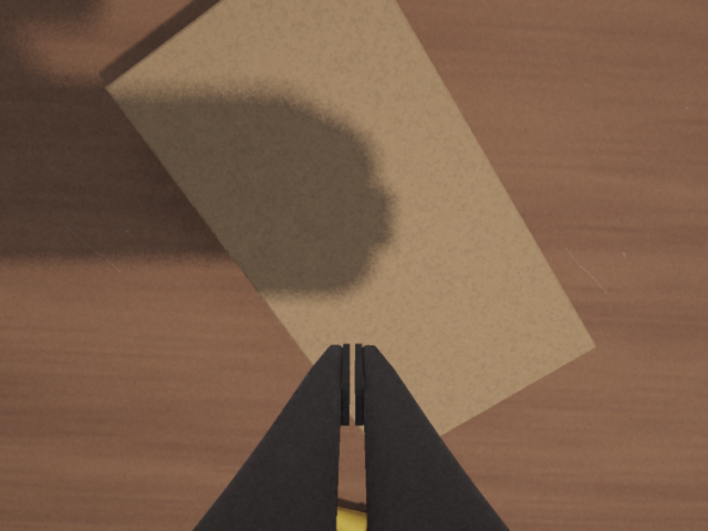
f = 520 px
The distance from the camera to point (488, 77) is 16.9 centimeters.
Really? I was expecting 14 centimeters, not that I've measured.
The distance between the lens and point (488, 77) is 16.9 centimeters.
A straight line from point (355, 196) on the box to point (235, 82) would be 4.6 centimeters long.
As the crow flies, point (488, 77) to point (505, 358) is 9.1 centimeters.
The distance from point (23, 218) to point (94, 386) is 6.6 centimeters.
